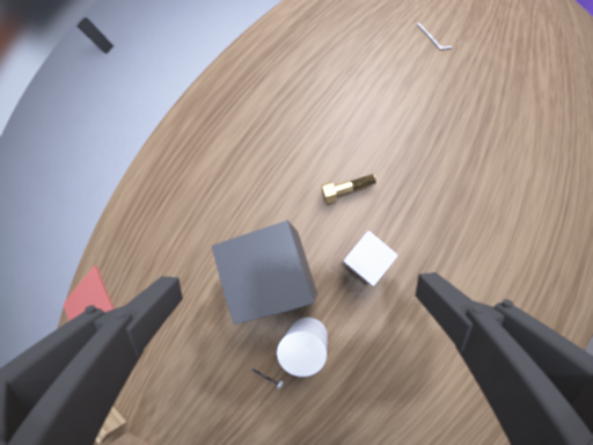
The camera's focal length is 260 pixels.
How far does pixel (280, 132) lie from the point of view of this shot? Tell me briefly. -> Along the camera's viewing axis, pixel (280, 132) is 19.8cm out.
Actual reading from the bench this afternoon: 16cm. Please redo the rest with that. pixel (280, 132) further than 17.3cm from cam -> no
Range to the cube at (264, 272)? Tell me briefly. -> The z-distance from the camera to the cube at (264, 272) is 10.8cm.
